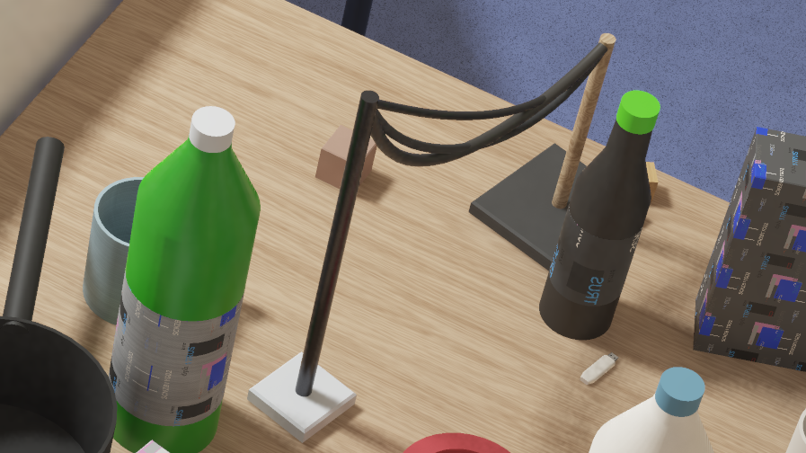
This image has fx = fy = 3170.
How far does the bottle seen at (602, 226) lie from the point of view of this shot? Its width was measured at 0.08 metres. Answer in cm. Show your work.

True span = 8.0 cm (your figure)
Opposite edges: (569, 203), (642, 226)
Span in the image = √((642 - 569)² + (226 - 203)²) = 77 px
Distance = focal length · true span / span in the image = 3170 · 8.0 / 77 = 329.4 cm
